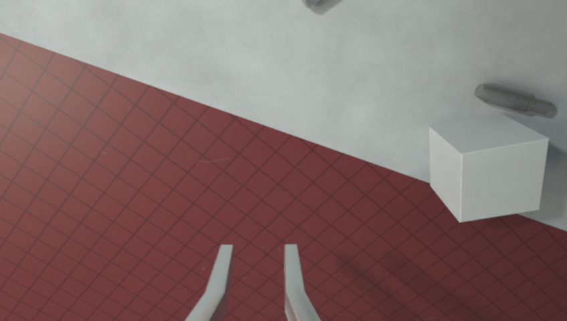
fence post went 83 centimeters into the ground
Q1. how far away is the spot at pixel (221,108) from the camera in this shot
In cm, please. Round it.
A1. The spot at pixel (221,108) has a depth from the camera of 22 centimeters.

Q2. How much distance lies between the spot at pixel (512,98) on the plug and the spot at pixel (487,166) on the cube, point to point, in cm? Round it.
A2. Between the spot at pixel (512,98) on the plug and the spot at pixel (487,166) on the cube, the distance is 5 centimeters.

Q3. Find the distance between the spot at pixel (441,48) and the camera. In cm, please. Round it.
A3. Along the camera's viewing axis, the spot at pixel (441,48) is 20 centimeters out.

